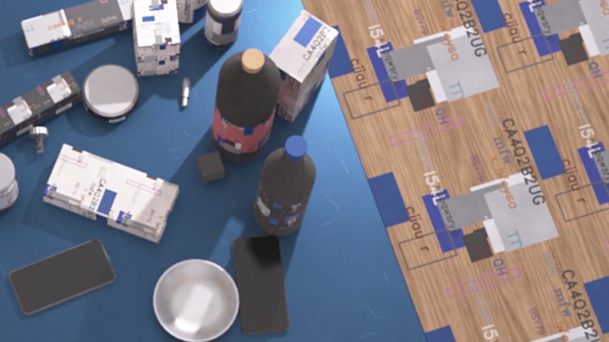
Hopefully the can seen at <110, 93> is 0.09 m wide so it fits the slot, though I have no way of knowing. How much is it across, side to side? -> 0.08 m
